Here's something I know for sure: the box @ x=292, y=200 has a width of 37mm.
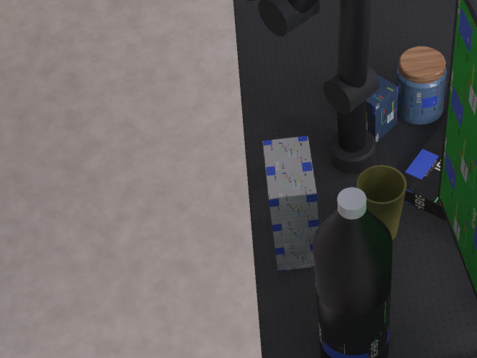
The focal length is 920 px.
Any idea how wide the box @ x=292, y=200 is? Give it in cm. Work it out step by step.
Physical size ≈ 3.7 cm, as given
There's nothing to calculate: the width is 3.7 cm.
